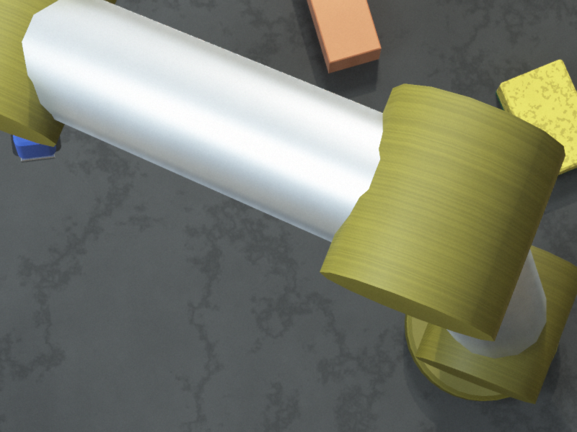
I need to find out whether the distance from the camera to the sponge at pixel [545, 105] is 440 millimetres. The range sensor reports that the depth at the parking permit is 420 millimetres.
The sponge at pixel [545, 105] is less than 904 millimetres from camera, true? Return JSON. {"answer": false}
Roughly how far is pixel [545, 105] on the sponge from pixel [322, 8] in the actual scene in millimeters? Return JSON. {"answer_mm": 202}
